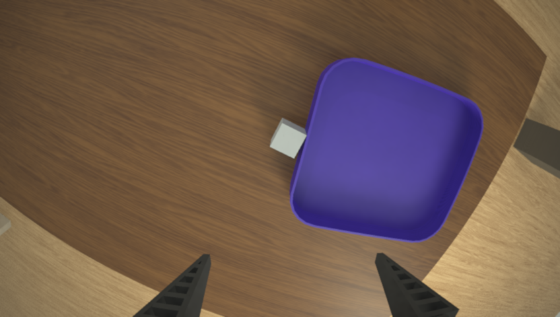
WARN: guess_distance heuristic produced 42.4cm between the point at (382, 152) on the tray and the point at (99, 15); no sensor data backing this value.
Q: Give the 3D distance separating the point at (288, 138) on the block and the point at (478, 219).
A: Around 168cm
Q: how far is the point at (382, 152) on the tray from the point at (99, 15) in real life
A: Around 51.6cm
